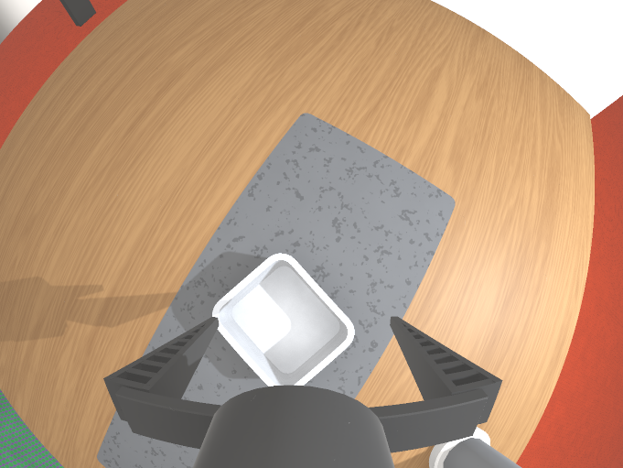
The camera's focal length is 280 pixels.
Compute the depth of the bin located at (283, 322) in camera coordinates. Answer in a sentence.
I'd say 0.305 m.

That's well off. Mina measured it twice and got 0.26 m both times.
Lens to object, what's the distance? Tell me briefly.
According to the information above, 0.26 m.

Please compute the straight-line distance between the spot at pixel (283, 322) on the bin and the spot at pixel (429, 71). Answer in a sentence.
It comes to 0.385 m.

